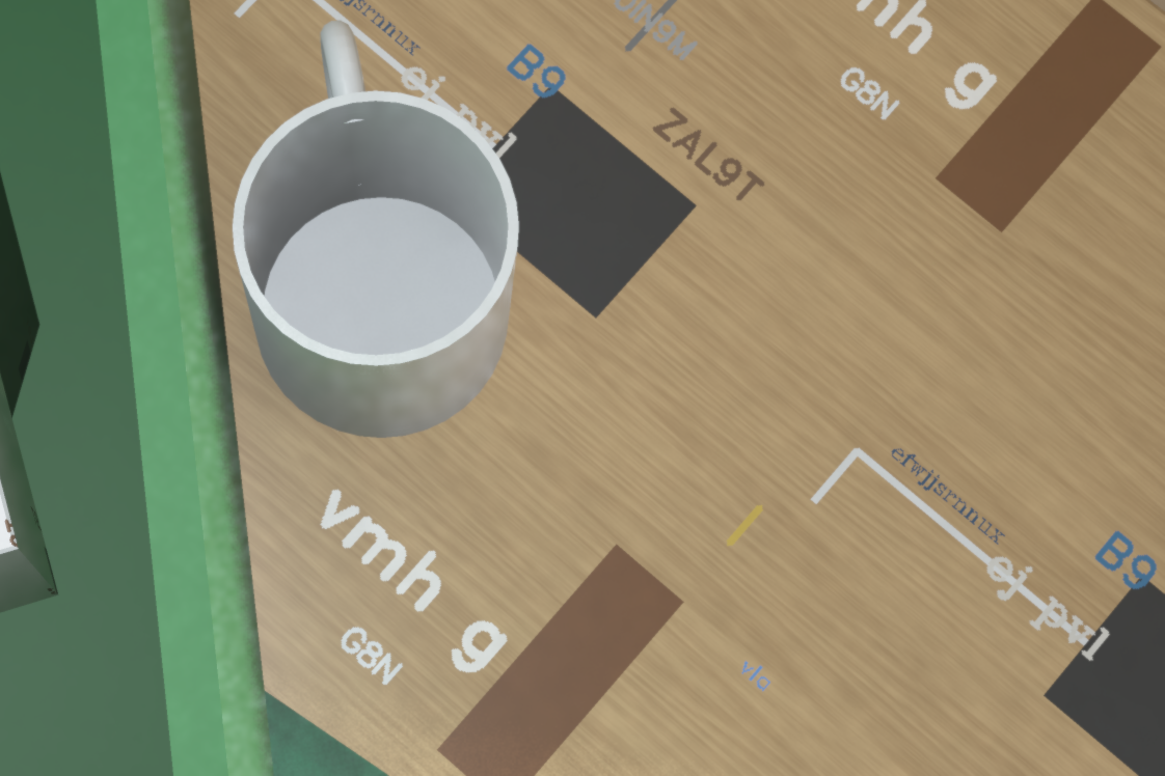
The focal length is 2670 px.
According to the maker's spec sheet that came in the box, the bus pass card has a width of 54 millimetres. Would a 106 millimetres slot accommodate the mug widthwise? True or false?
true

